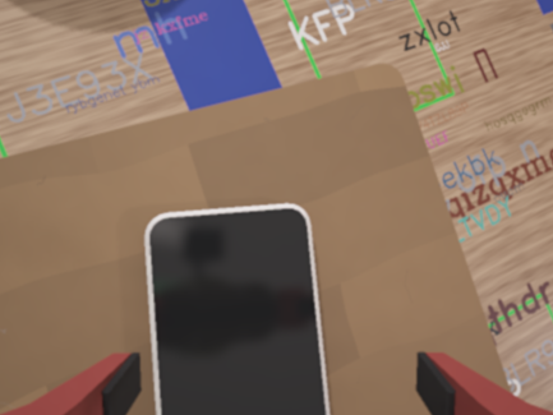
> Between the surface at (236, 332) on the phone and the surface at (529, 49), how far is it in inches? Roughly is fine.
About 9in
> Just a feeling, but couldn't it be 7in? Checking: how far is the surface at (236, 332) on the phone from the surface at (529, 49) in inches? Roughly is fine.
About 9in
